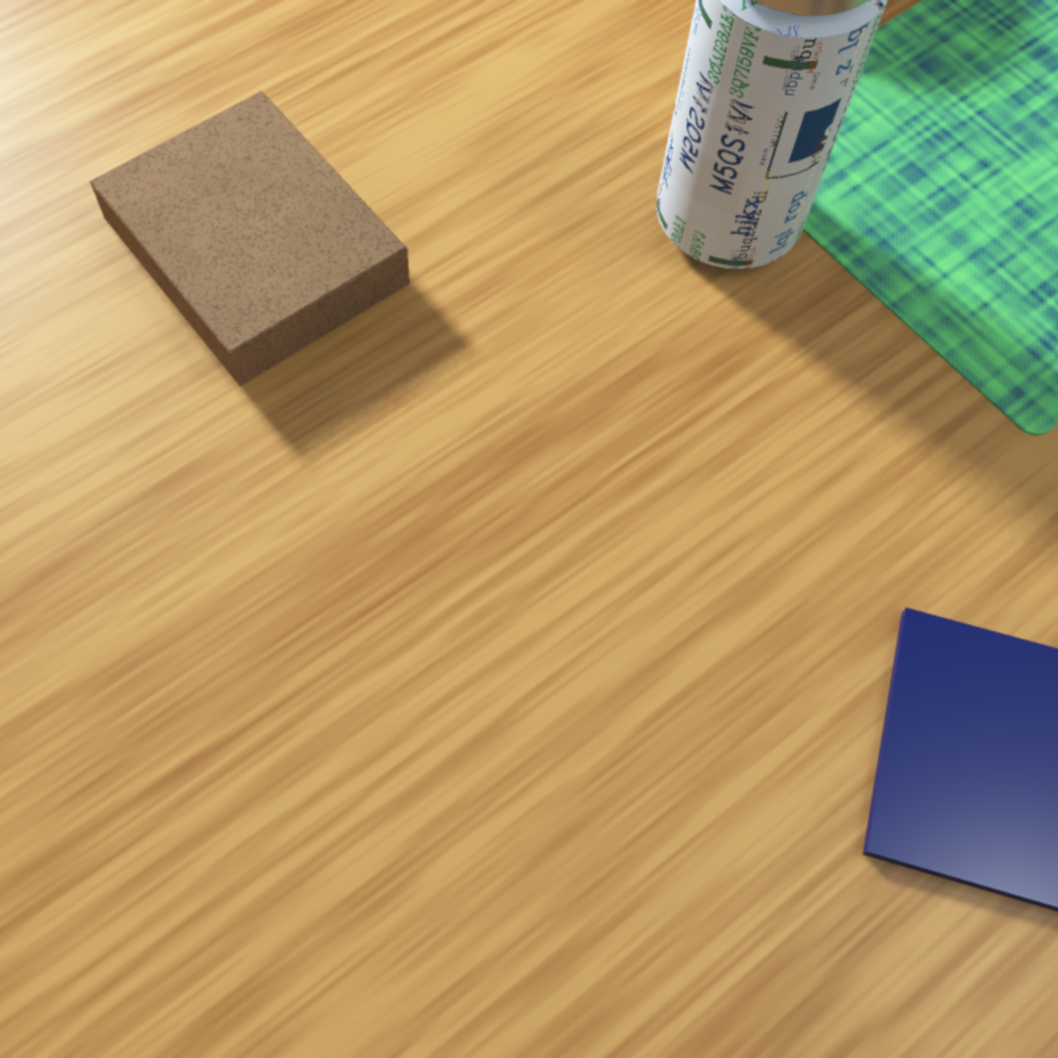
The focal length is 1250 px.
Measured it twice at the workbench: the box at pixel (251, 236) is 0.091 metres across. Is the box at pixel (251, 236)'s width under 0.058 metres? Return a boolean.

false

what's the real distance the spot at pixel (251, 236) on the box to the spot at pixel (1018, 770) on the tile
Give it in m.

approximately 0.365 metres

